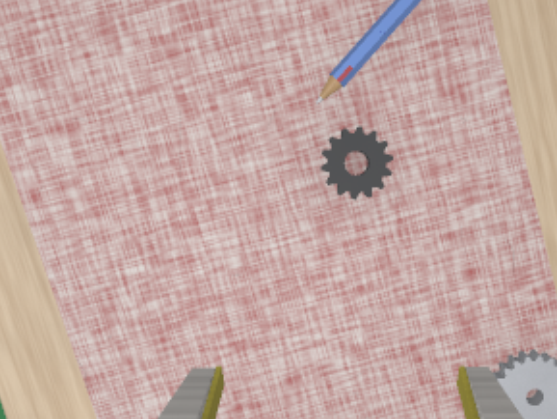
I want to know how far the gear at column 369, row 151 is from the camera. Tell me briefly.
The gear at column 369, row 151 is at a depth of 10.1 inches.

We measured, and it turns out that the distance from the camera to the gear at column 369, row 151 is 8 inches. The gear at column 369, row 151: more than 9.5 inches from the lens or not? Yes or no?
no

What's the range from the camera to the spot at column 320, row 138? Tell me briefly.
The distance between the lens and the spot at column 320, row 138 is 8.5 inches.

